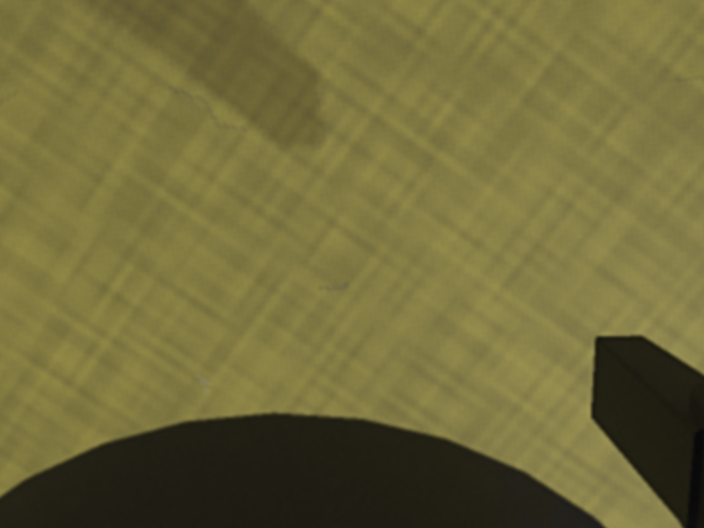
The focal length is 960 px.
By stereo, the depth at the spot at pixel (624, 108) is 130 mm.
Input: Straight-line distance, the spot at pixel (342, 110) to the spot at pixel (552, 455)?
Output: Straight line: 58 mm.
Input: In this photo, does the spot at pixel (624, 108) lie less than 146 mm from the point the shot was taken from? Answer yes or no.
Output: Yes
